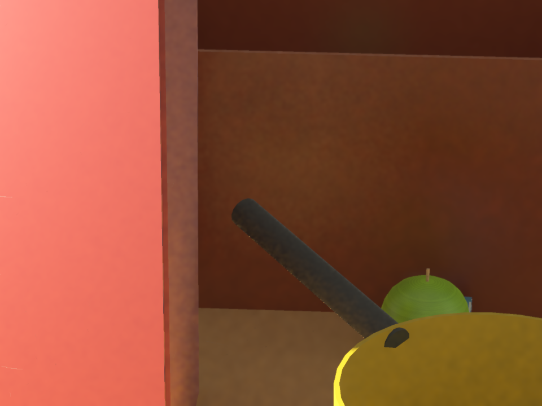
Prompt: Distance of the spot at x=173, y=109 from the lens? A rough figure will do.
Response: 33 inches

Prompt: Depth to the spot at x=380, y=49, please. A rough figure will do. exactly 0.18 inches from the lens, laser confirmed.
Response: Roughly 54 inches. The 0.18 inches figure must have the wrong number or unit.

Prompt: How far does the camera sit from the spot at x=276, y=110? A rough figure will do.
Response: 44 inches

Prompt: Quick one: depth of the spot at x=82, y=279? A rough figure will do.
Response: 34 inches

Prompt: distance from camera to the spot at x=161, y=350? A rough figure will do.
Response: 34 inches

